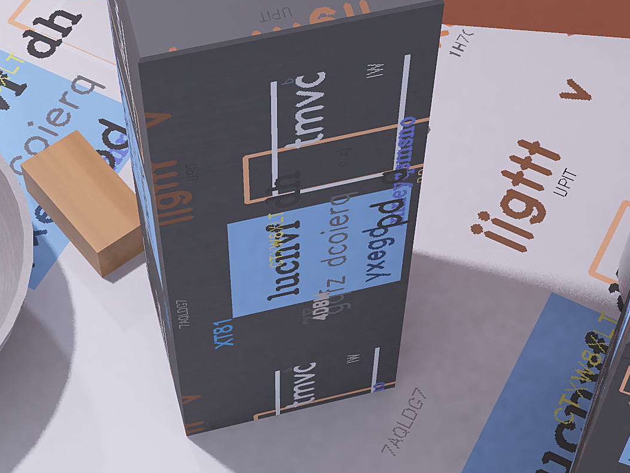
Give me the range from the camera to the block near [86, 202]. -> Somewhere near 20.5 inches.
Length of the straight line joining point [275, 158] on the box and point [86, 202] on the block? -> That's roughly 6.3 inches.
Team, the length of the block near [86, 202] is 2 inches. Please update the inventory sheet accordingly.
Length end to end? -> 2 inches.
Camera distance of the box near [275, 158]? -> 15.2 inches from the camera.
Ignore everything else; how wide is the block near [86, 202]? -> 1.1 inches
